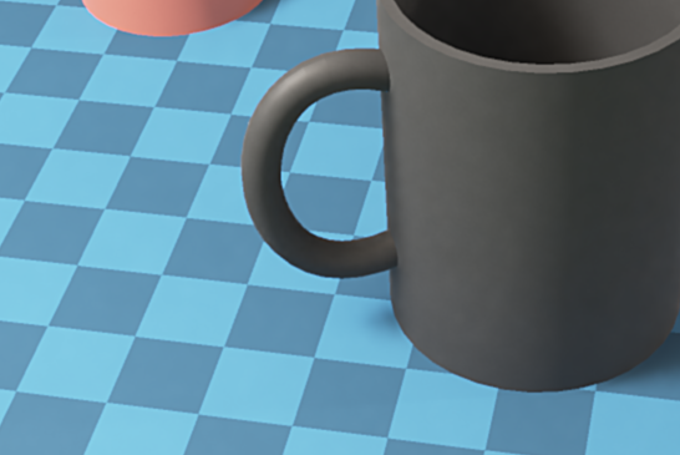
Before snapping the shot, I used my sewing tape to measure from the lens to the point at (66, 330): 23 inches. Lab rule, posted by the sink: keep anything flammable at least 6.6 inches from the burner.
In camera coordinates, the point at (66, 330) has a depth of 23 inches.
